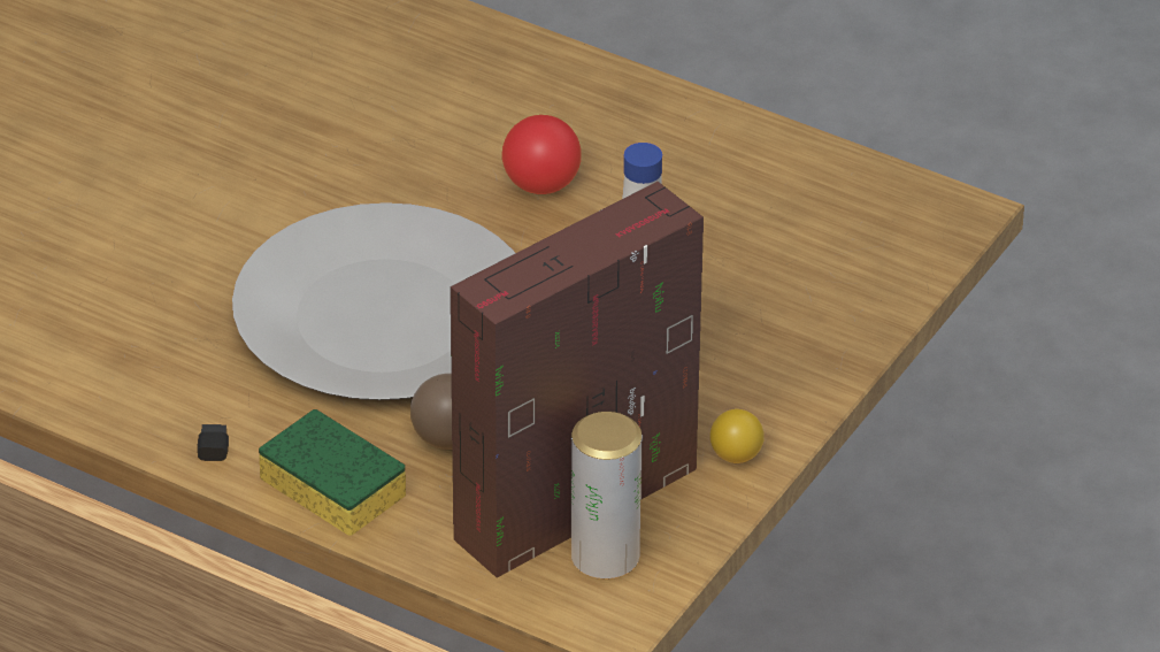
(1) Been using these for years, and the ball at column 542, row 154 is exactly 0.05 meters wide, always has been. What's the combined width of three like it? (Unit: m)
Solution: 0.15
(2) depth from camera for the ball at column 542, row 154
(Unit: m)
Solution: 3.28
